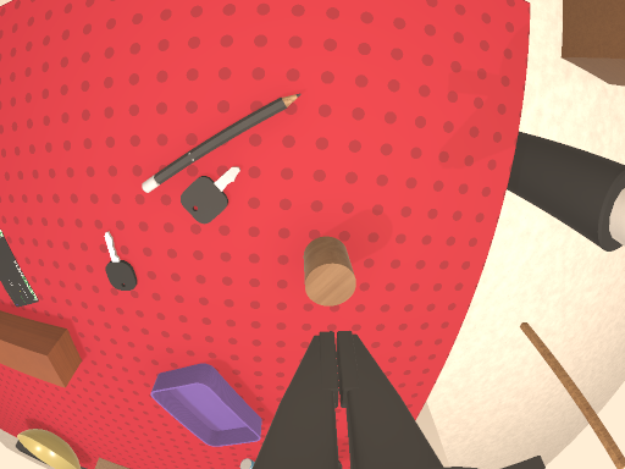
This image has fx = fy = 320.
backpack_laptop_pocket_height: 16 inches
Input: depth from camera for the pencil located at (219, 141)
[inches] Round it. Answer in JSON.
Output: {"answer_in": 7}
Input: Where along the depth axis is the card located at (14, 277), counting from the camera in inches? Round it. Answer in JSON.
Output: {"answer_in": 9}
